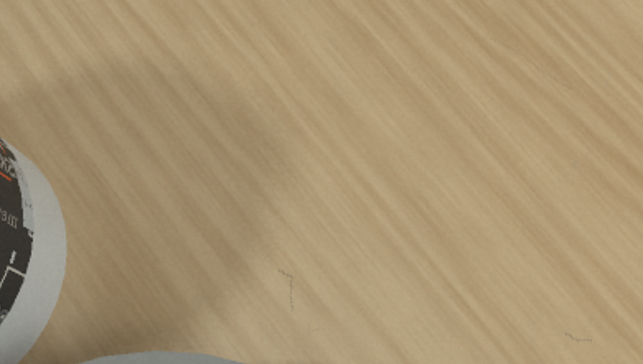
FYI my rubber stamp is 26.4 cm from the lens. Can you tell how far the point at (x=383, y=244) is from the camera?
About 21 cm.
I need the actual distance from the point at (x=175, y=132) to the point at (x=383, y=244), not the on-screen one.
About 5.3 cm.
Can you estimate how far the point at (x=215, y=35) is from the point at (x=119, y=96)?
About 2.5 cm.
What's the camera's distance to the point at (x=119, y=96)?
About 23.4 cm.
